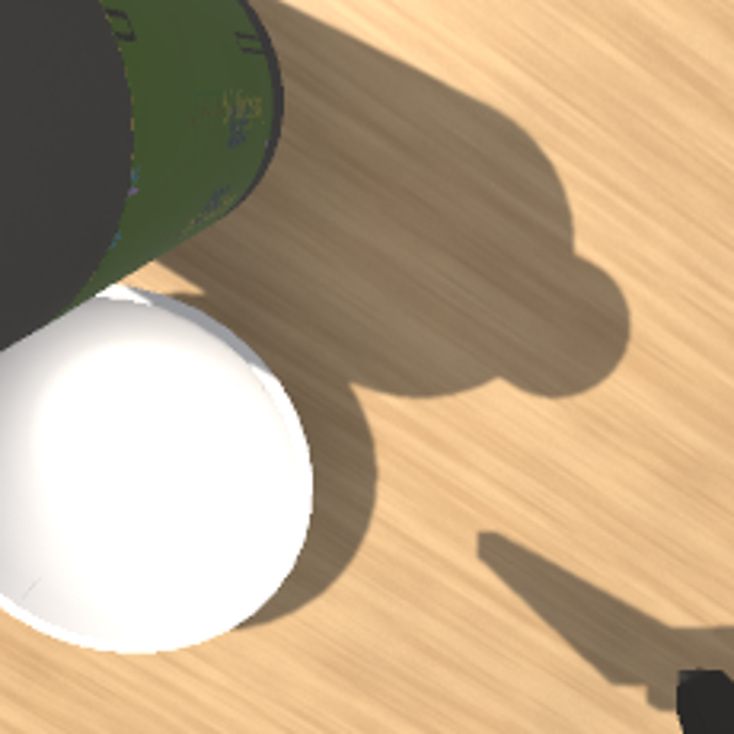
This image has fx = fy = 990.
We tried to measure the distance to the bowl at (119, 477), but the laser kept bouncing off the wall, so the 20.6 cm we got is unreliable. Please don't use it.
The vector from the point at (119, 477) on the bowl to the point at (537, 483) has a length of 10.9 cm.
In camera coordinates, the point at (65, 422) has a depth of 25.8 cm.
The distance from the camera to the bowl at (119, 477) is 26.1 cm.
